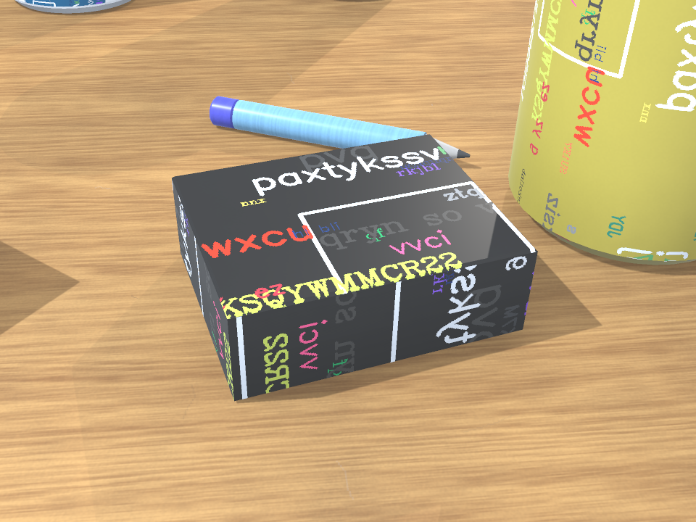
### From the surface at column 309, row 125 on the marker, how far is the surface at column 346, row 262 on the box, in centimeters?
11.6

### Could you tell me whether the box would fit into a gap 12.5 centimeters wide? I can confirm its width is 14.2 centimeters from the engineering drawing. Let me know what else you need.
No

